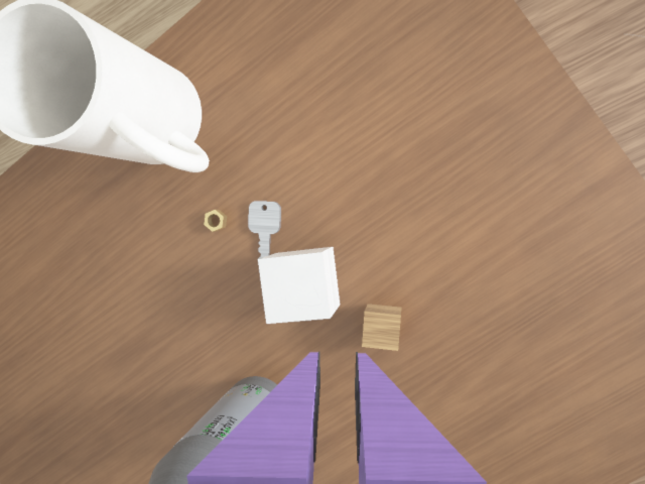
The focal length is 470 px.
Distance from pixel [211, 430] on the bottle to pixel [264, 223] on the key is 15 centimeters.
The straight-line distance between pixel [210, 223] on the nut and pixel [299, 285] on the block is 10 centimeters.
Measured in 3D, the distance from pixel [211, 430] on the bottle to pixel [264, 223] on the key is 15 centimeters.
